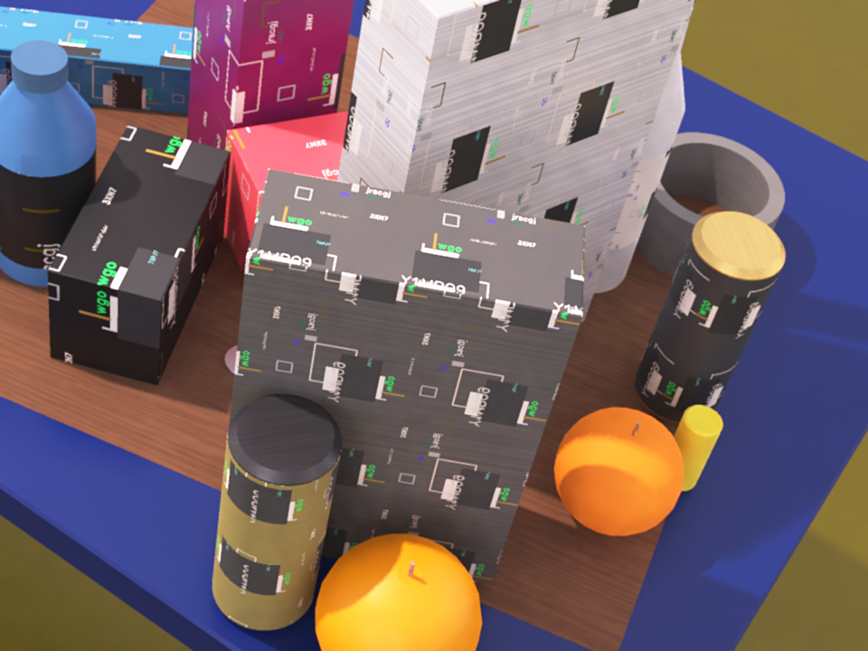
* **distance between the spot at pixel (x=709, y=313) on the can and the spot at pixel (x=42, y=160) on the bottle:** 0.38 m
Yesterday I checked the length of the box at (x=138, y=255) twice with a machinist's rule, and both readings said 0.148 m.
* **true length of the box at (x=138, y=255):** 0.148 m
